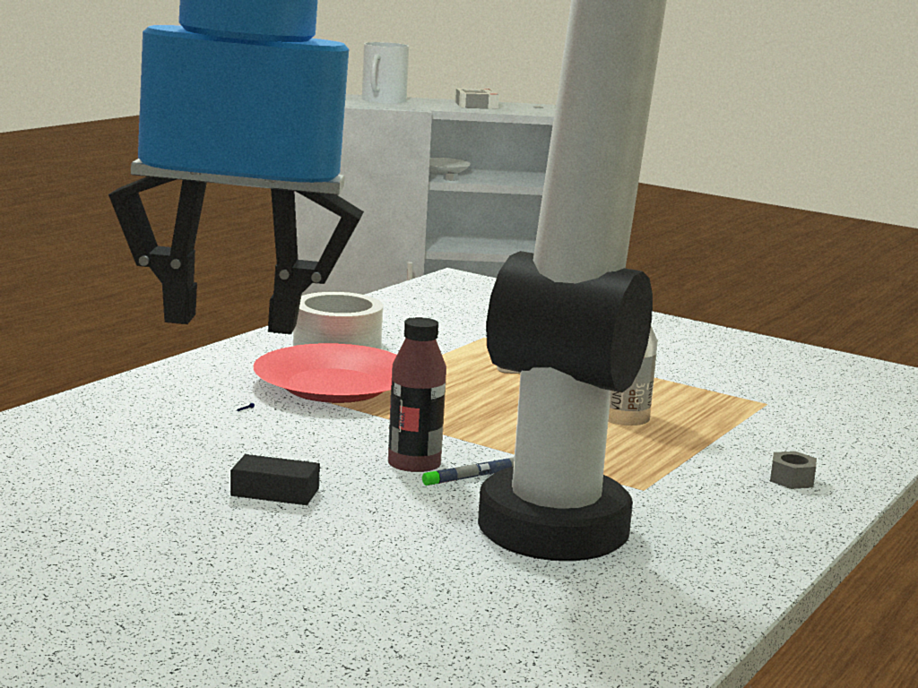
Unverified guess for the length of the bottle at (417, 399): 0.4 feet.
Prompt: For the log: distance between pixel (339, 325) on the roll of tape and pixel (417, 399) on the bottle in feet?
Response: 1.1

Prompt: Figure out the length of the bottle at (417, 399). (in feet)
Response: 0.5

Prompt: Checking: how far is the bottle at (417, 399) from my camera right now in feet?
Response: 4.2

